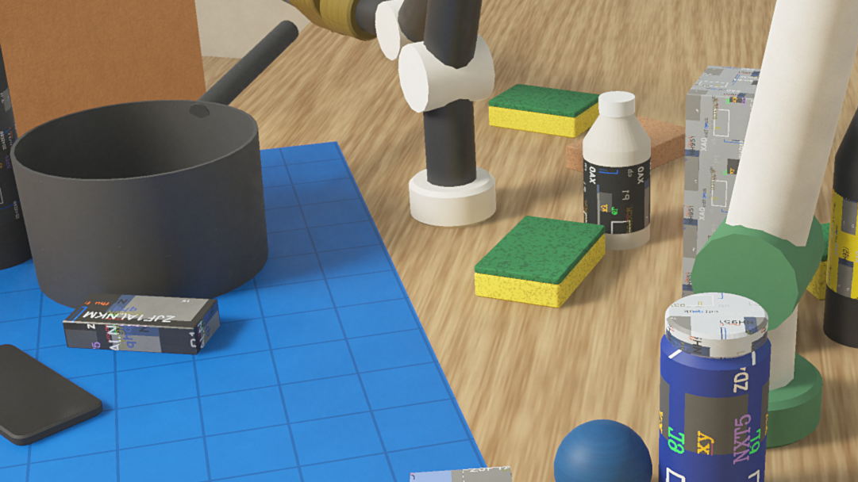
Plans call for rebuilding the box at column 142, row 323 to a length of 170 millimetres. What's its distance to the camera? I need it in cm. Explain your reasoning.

Actual size ≈ 11.4 cm
Opposite edges: (64, 319), (217, 327)
Size in the image = √((217 − 64)² + (327 − 319)²) = 153 px
Focal length ≈ 1450 px
Distance from the camera = focal length × actual size / size in the image = 1450 × 11.4 / 153 = 108.0 cm
